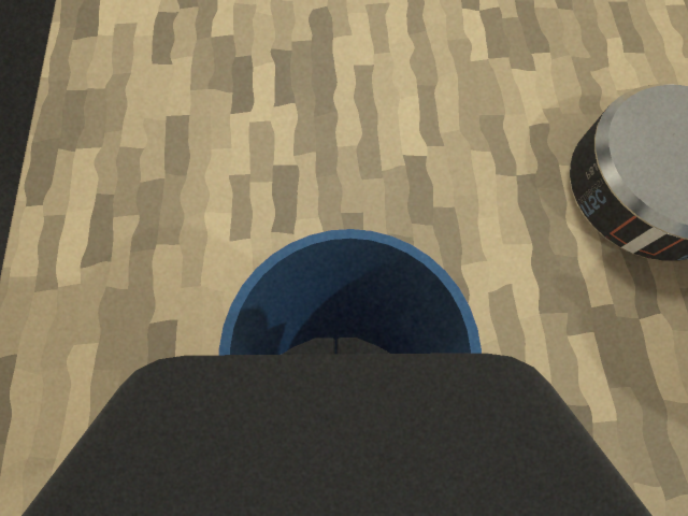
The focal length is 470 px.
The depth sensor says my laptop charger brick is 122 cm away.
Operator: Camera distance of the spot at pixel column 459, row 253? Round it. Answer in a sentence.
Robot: The scene depth at the spot at pixel column 459, row 253 is 24 cm.
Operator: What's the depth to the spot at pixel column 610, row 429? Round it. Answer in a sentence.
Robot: In camera coordinates, the spot at pixel column 610, row 429 has a depth of 21 cm.
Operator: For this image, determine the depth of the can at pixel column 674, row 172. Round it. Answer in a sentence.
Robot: The depth of the can at pixel column 674, row 172 is 22 cm.
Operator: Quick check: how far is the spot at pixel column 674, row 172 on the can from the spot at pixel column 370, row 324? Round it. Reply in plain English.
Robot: Straight-line distance, the spot at pixel column 674, row 172 on the can to the spot at pixel column 370, row 324: 15 cm.
